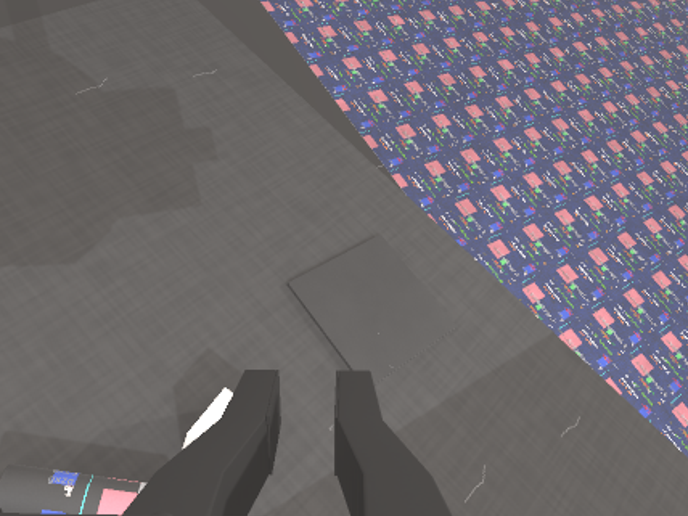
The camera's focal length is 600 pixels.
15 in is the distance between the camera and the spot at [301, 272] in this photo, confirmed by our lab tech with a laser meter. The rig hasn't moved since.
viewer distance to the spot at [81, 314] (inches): 13
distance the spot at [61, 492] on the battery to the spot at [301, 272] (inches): 7
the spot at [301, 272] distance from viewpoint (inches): 15
